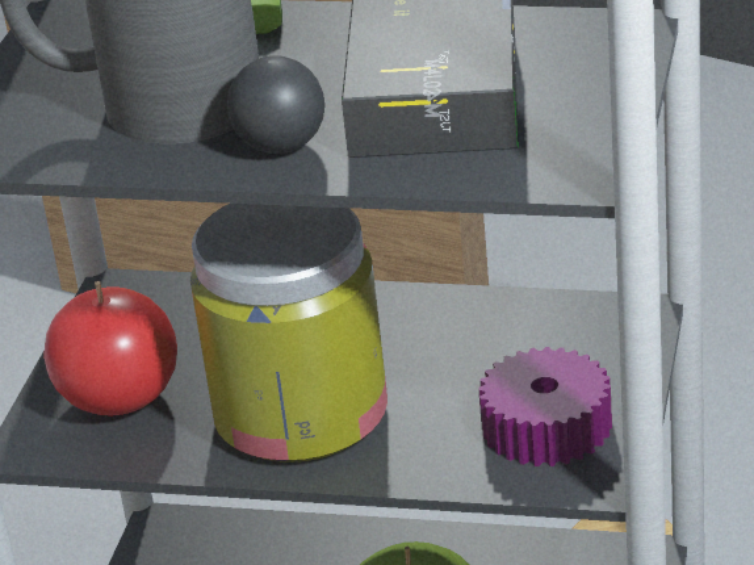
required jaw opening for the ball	39 mm.
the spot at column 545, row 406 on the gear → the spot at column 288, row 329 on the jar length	121 mm.
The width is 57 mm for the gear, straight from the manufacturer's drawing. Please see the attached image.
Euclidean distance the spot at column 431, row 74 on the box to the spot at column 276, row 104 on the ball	65 mm.
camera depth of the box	903 mm.
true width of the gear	57 mm.
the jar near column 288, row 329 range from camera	946 mm.
